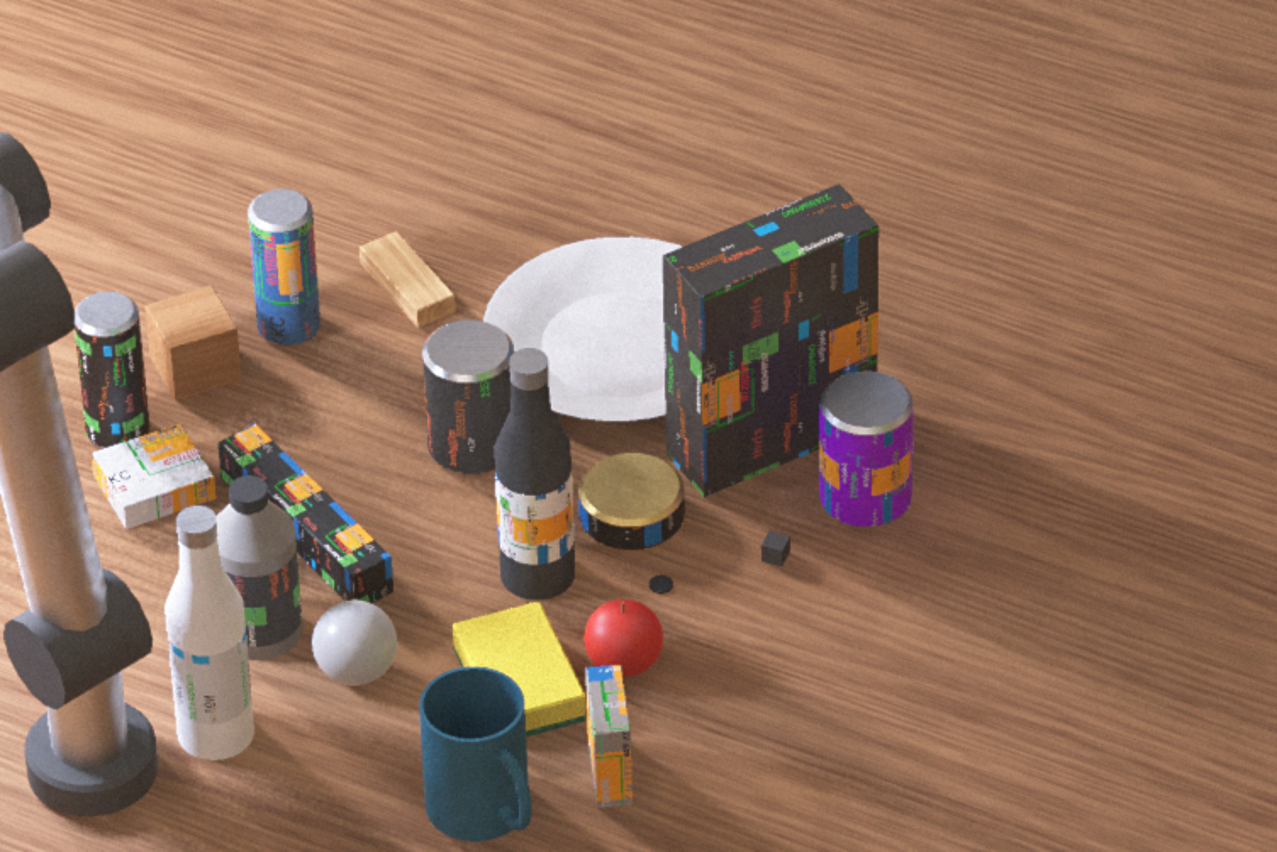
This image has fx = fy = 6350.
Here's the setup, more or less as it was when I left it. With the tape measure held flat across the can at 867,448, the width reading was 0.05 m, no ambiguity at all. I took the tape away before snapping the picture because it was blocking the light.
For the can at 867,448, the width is 0.05 m.
